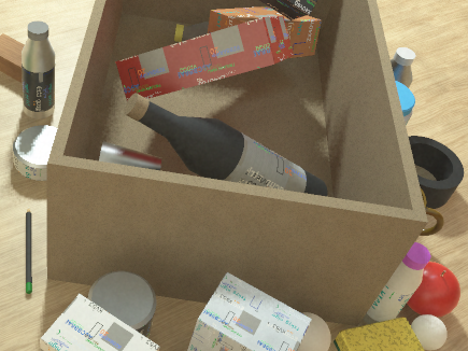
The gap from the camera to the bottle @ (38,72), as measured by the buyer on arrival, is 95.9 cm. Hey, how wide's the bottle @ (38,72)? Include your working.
Depth ≈ 95.9 cm (as stated)
Edge pixels: (22, 69), (54, 69)
Apparent span = 54 − 22 = 32 px
Focal length ≈ 660 px
Physical span = depth × apparent span / focal length = 95.9 × 32 / 660 = 4.6 cm
